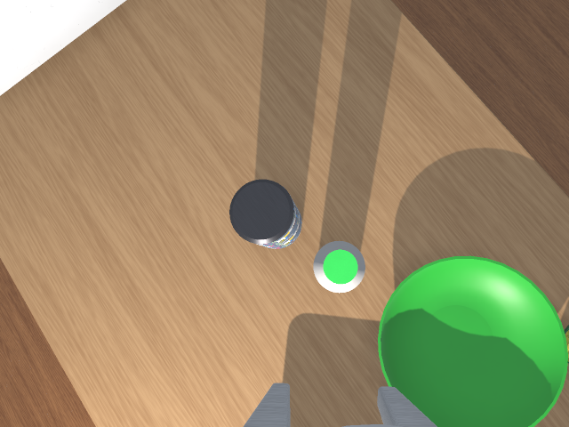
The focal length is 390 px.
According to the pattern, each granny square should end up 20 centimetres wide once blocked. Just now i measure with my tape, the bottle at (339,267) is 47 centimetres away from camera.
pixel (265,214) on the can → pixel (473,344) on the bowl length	40 centimetres
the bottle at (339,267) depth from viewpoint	47 centimetres
